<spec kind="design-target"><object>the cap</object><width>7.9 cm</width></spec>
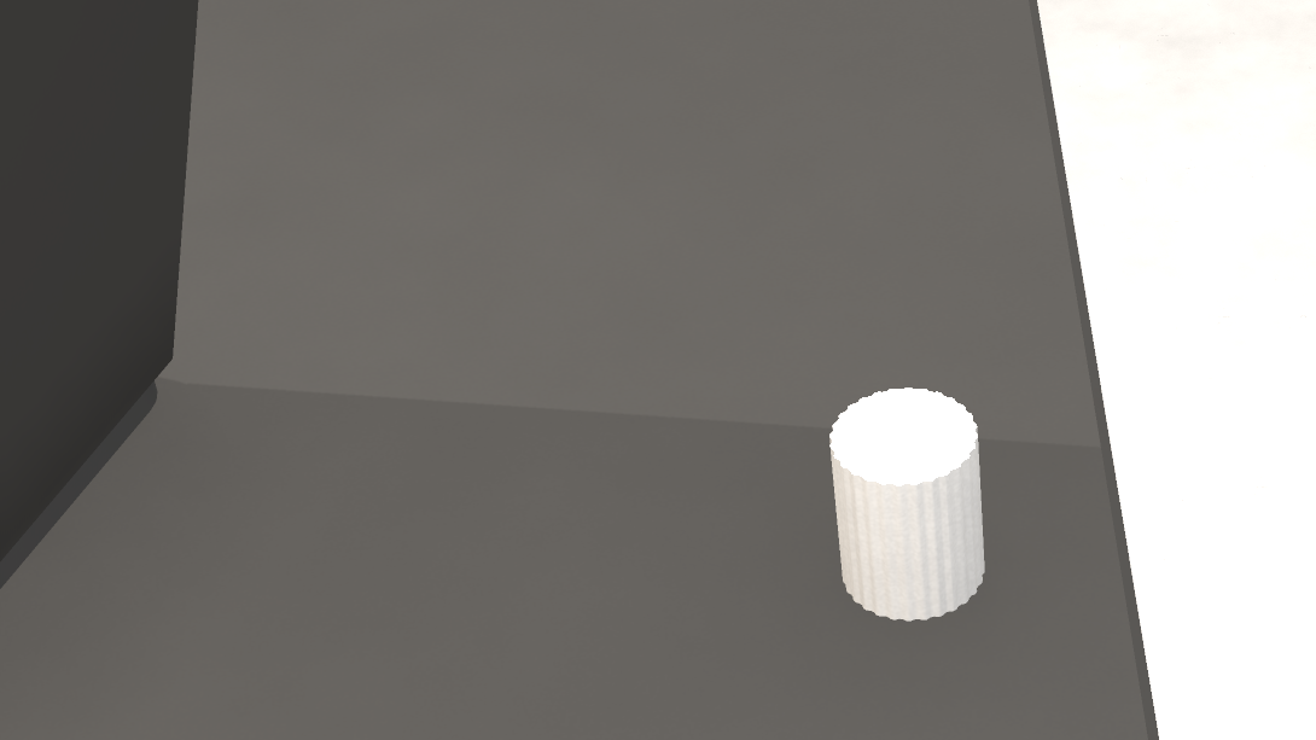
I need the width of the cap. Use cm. Something like 2.3 cm.
